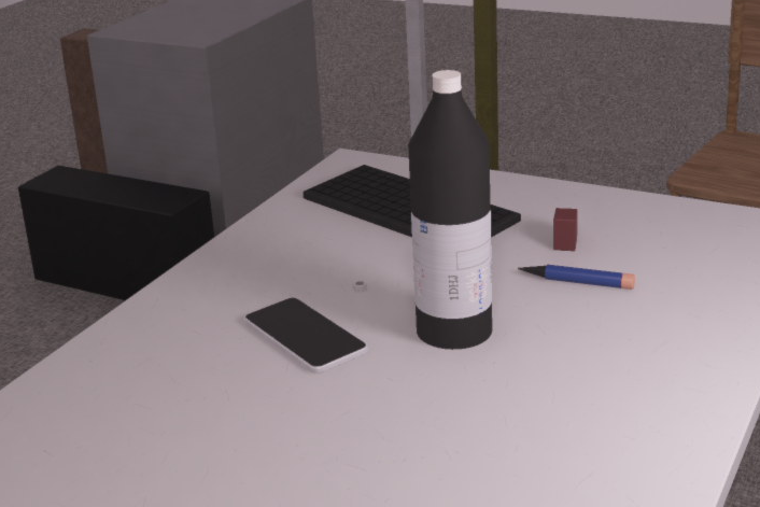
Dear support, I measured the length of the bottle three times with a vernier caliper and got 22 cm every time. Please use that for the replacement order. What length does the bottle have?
22 cm

